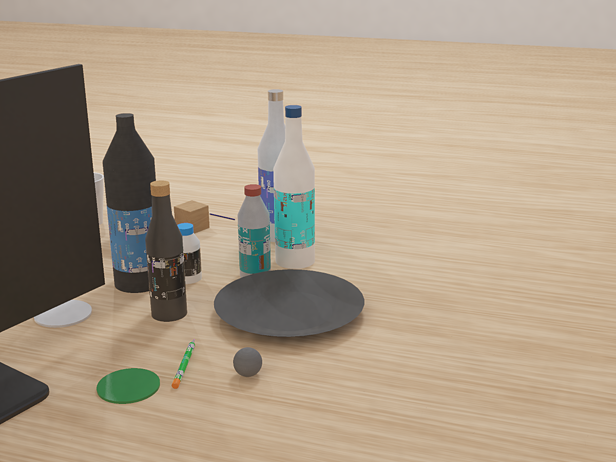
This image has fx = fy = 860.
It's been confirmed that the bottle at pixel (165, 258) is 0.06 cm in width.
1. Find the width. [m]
Roughly 0.06 m. The 0.06 cm figure must have the wrong number or unit.
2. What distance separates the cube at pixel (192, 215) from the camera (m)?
1.76 m
